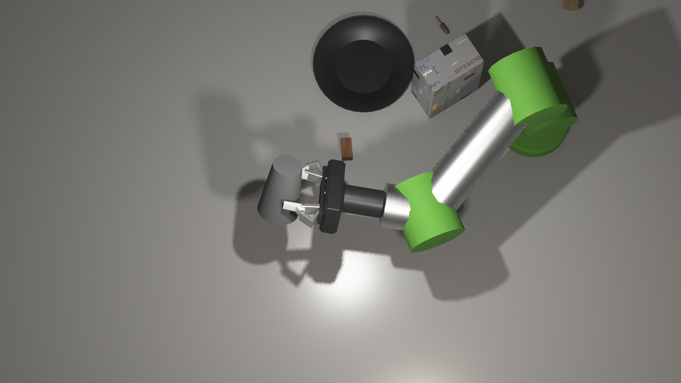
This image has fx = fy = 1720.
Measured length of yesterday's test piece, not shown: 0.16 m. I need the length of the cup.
approx. 0.11 m
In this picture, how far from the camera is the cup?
approx. 2.72 m
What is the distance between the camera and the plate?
approx. 3.01 m
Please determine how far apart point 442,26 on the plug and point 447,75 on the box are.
approx. 0.21 m
